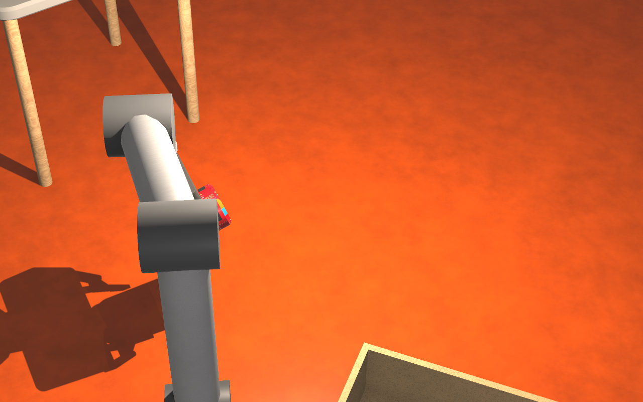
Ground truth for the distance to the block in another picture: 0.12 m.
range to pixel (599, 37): 2.72 m
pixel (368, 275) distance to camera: 2.1 m
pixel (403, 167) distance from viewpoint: 2.34 m
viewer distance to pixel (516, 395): 1.75 m
